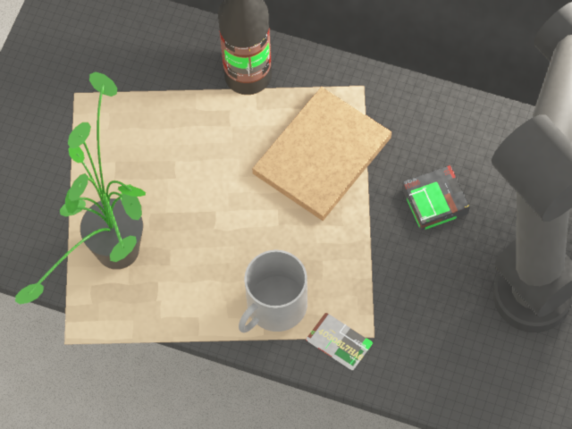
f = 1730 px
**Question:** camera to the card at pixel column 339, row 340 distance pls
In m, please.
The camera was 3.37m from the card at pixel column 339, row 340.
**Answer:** 3.37

